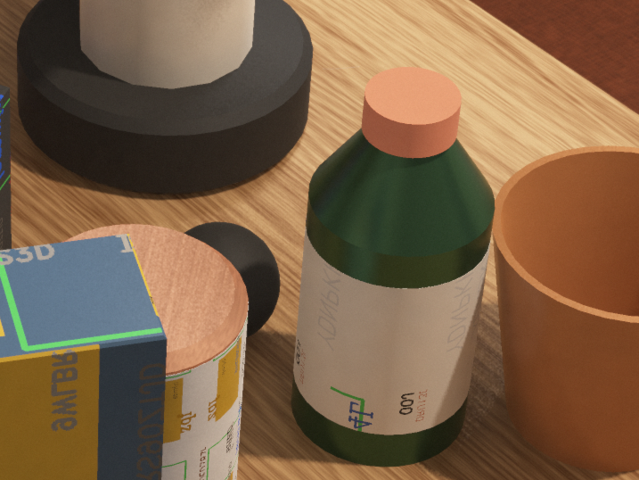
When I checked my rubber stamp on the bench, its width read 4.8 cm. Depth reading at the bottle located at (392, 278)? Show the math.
Actual span ≈ 5.8 cm
Edges: (303, 258), (485, 275)
Span in the image = √((485 − 303)² + (275 − 258)²) = 183 px
Focal length ≈ 2590 px
Depth = focal length × actual span / span in the image = 2590 × 5.8 / 183 = 82.1 cm
